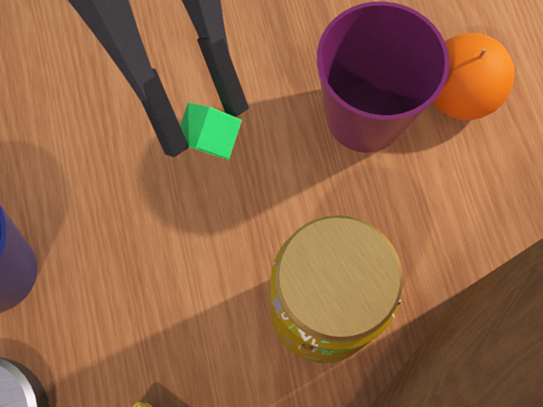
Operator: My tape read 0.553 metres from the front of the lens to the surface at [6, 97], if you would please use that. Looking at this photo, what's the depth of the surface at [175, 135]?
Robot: 0.306 metres
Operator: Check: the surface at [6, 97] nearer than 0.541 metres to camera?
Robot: no
